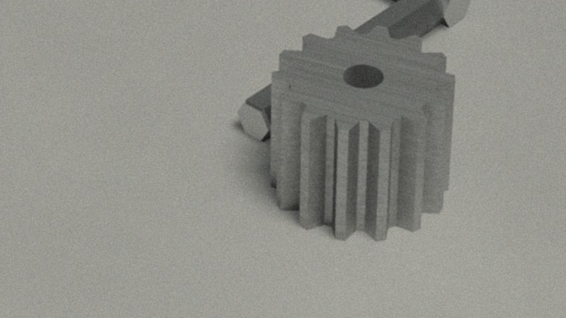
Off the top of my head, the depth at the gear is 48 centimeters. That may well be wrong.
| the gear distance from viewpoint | 40 centimeters |
